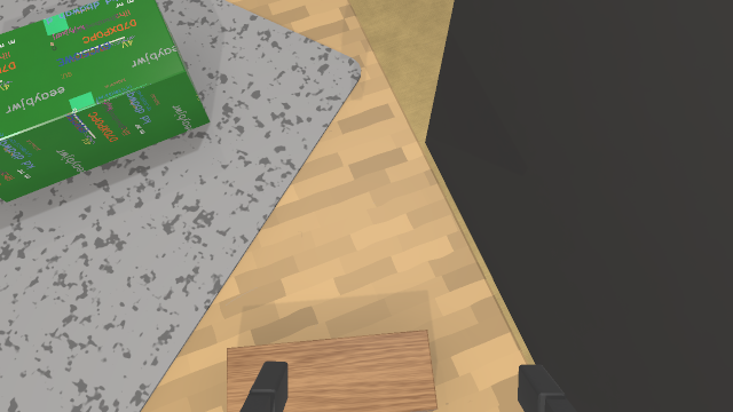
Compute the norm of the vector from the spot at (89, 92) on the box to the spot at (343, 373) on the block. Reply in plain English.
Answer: Just about 22.7 cm.
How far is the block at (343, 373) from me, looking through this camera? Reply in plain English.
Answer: Its depth is about 31.5 cm.
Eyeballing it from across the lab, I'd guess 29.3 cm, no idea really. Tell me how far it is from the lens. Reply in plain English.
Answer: The camera is 31.5 cm from the block at (343, 373).
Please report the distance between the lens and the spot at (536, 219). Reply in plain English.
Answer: Roughly 97.5 cm from the viewpoint.
